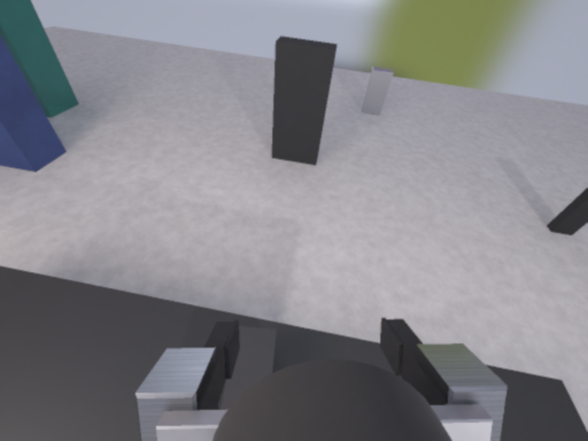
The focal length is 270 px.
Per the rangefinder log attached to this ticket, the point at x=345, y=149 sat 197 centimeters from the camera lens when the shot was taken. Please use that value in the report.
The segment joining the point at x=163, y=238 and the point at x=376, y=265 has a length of 99 centimeters.
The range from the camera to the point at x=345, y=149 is 197 centimeters.
